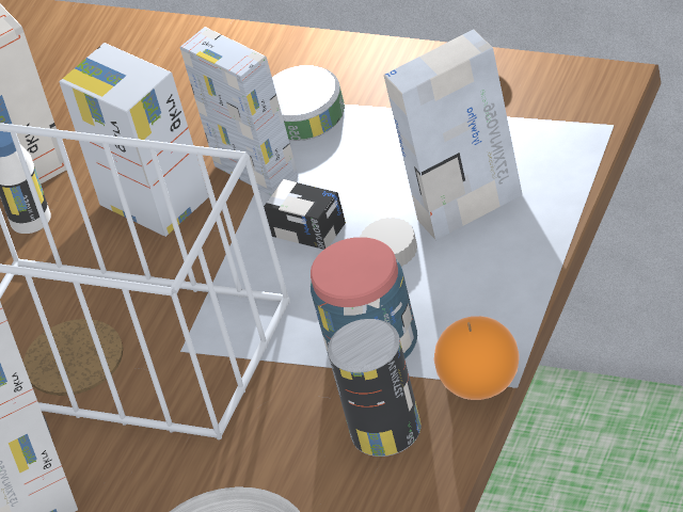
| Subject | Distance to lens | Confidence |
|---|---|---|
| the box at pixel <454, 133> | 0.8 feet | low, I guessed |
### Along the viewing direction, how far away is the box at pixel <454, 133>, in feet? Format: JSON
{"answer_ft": 9.8}

